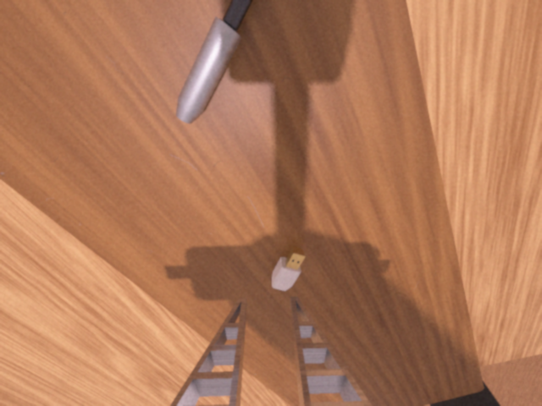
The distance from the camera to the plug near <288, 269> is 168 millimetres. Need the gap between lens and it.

168 millimetres

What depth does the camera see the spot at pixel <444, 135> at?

137 millimetres

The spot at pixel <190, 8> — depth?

103 millimetres

